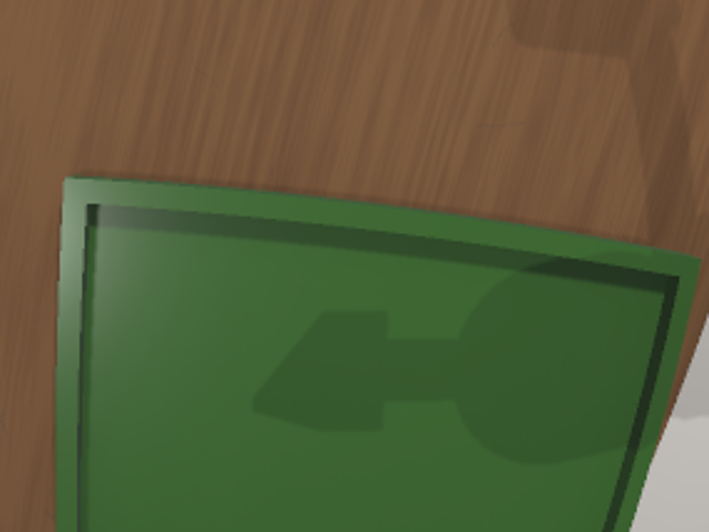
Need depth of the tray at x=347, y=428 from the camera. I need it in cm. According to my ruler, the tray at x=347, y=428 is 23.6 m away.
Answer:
About 23.6 centimetres, going by the photo. Is 23.6 m a typo?
